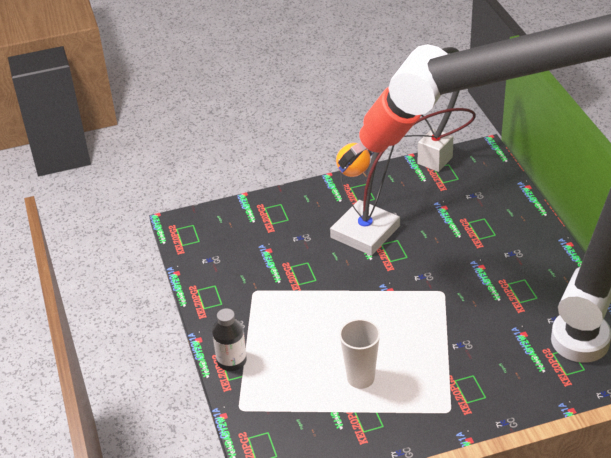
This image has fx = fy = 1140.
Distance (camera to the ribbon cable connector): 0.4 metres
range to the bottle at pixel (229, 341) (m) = 2
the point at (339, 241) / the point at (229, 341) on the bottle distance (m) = 0.4
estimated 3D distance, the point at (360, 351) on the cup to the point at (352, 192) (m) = 0.6
